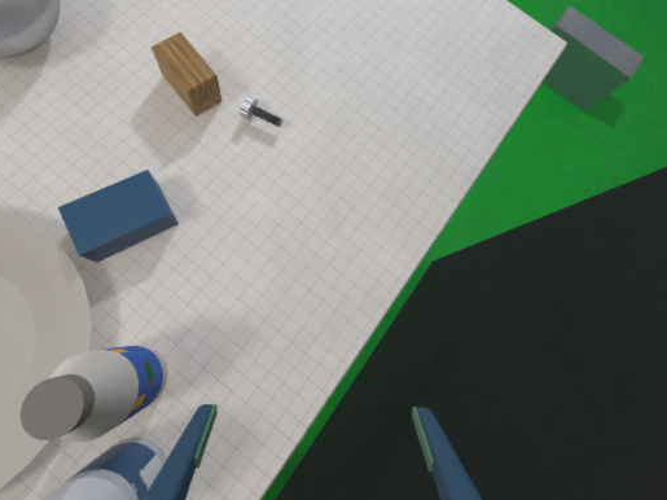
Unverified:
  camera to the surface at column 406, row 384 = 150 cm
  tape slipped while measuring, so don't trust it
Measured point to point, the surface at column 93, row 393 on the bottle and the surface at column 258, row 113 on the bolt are 27.9 cm apart.
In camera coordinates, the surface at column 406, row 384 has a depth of 82.2 cm.
